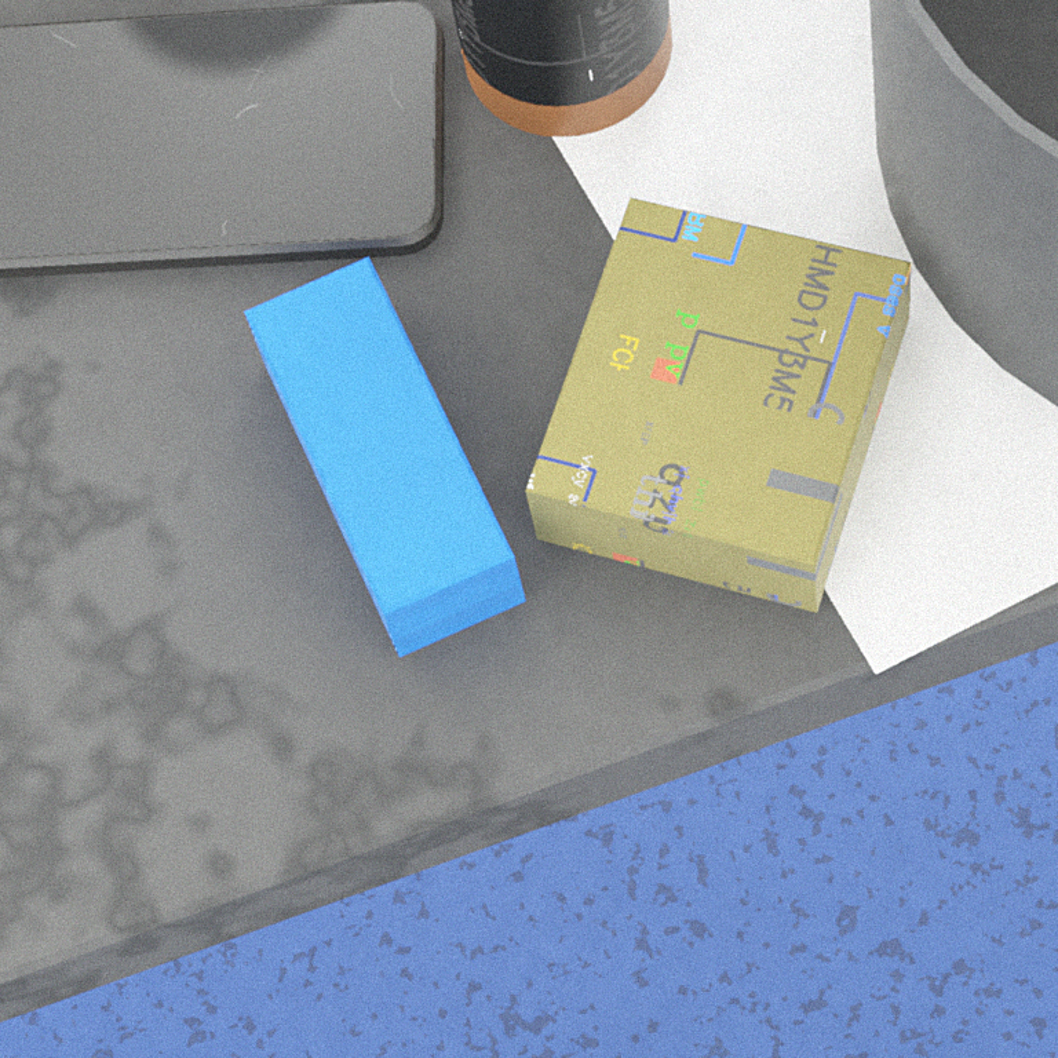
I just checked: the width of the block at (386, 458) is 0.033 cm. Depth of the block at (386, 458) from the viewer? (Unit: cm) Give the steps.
0.033 cm can't be right, so I'll go by the picture.
Physical size ≈ 3.3 cm
Endpoints: (322, 485), (449, 426)
Size in the image = √((449 - 322)² + (485 - 426)²) = 140 px
Focal length ≈ 3180 px
Distance = focal length × physical size / size in the image = 3180 × 3.3 / 140 = 75.0 cm
